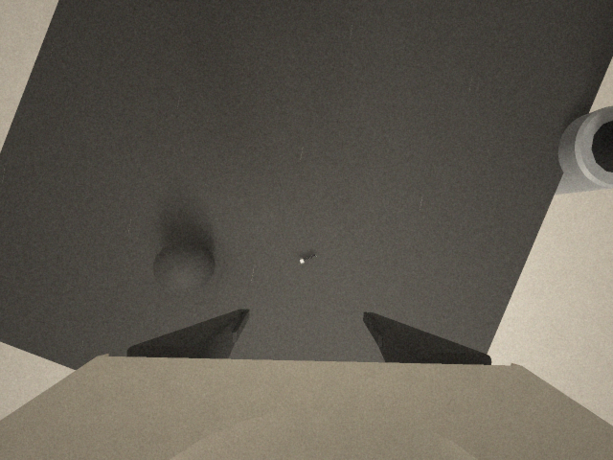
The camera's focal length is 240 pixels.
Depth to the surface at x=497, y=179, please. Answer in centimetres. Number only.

27.9

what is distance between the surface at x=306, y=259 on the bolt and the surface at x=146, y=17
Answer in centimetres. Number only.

32.4

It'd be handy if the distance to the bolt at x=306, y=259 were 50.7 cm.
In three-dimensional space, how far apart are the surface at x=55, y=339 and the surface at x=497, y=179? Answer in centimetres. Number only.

54.4

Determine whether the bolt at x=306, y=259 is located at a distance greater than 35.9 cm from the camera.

No

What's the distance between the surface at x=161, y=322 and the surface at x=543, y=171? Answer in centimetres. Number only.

47.9

